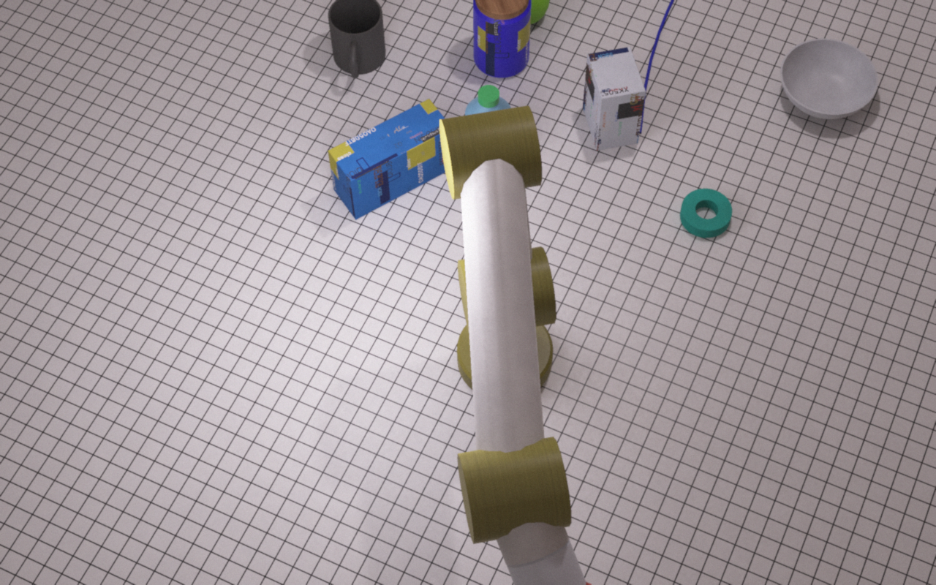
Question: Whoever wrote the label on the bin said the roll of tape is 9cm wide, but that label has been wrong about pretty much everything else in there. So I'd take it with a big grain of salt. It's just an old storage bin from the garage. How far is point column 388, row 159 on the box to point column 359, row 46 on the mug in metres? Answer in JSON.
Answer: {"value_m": 0.23}

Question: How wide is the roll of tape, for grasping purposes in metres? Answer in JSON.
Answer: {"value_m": 0.07}

